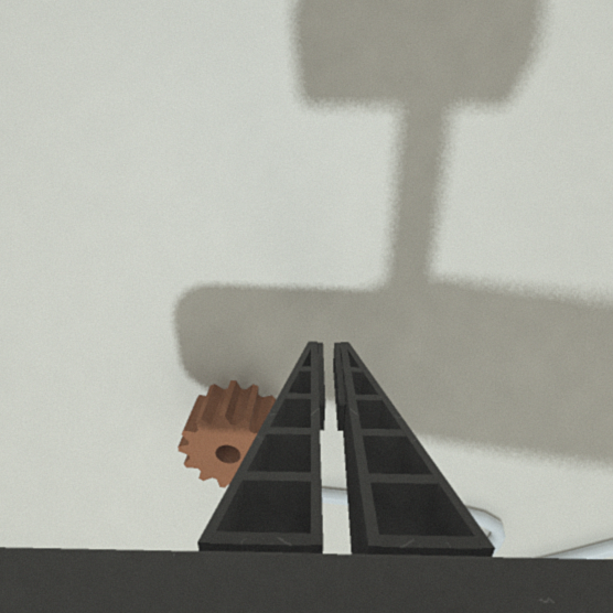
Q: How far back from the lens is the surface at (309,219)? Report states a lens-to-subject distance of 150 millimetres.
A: 150 millimetres
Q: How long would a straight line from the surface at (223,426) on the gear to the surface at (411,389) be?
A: 81 millimetres
